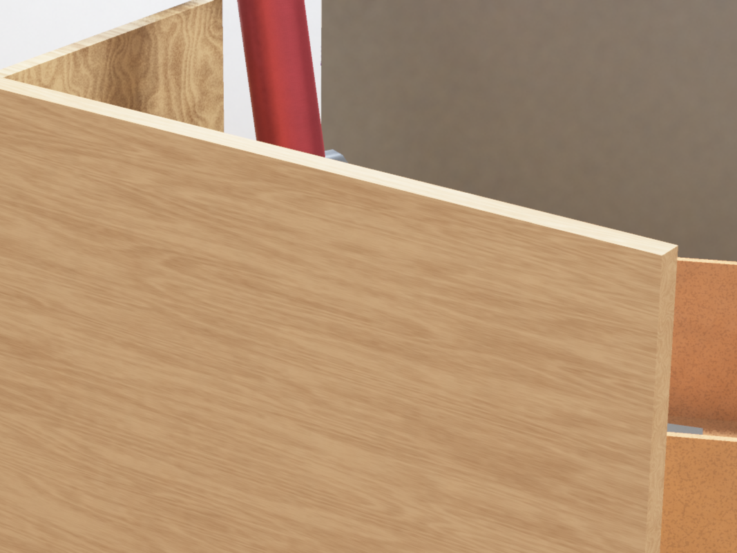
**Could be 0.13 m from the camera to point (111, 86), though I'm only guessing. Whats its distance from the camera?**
About 2.72 m

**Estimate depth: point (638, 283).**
About 1.55 m

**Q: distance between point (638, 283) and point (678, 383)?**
About 1.02 m

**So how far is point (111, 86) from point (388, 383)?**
About 1.11 m

